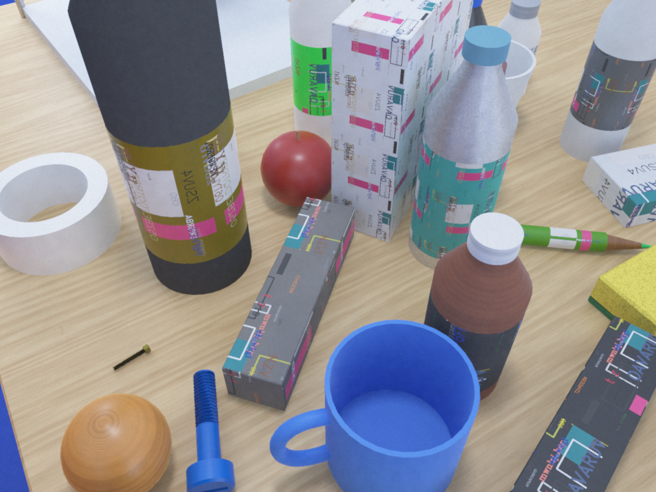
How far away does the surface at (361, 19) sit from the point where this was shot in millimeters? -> Depth: 417 millimeters.
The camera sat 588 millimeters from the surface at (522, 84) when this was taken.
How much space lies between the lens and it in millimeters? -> Using the given value, 588 millimeters.
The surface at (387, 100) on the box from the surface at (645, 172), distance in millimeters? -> It comes to 282 millimeters.
